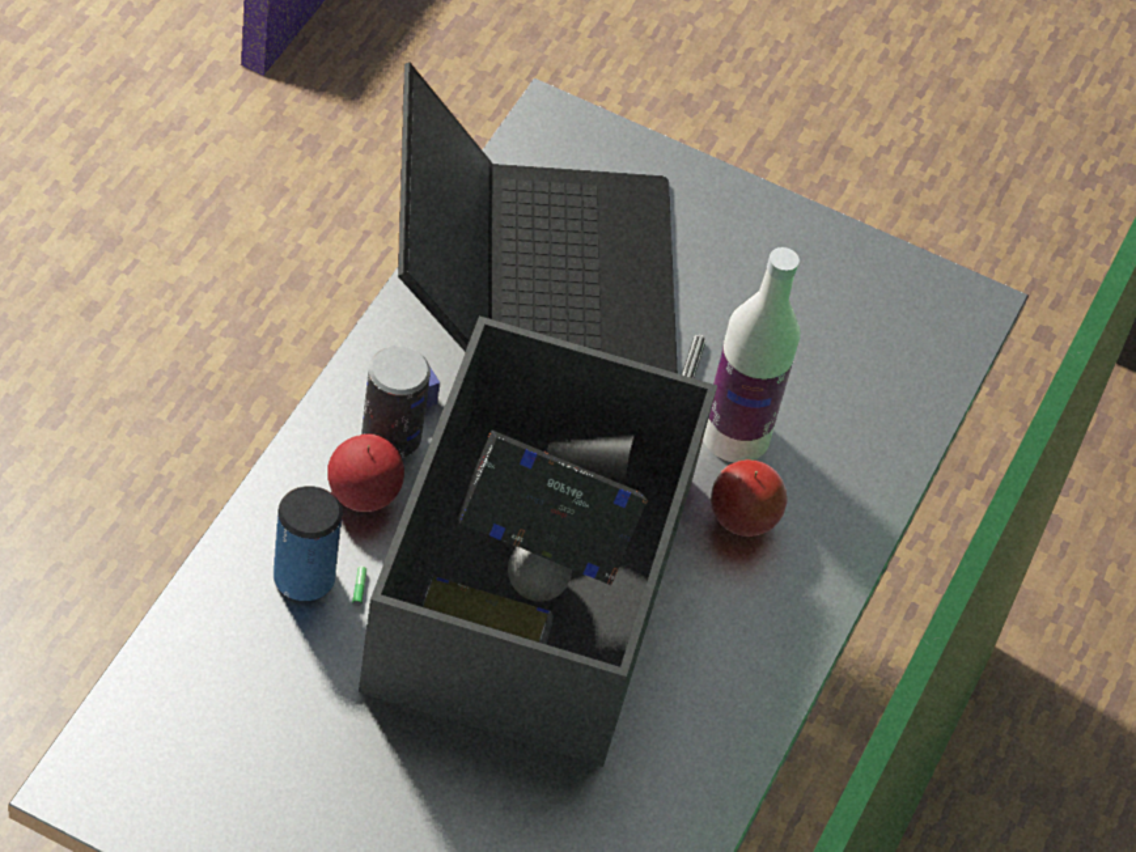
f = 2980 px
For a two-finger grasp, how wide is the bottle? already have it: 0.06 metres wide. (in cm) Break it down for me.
Real size ≈ 6.0 cm (your figure)
Answer: 6.0 cm
